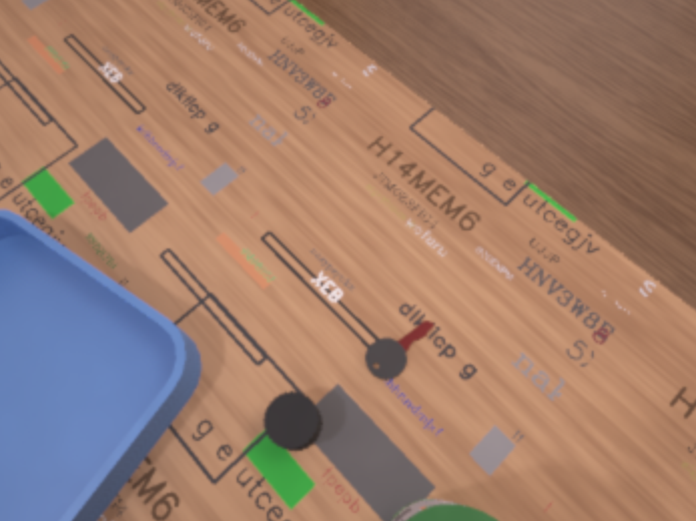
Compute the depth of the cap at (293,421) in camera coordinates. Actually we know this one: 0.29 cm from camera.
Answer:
About 0.294 meters, going by the photo. Is 0.29 cm a typo?
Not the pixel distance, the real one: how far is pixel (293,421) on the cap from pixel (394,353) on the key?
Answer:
roughly 0.075 meters
